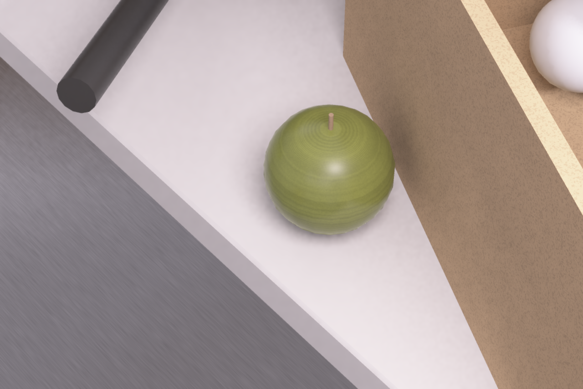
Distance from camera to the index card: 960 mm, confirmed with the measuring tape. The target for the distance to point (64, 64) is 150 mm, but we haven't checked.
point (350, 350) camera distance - 664 mm
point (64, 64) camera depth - 790 mm
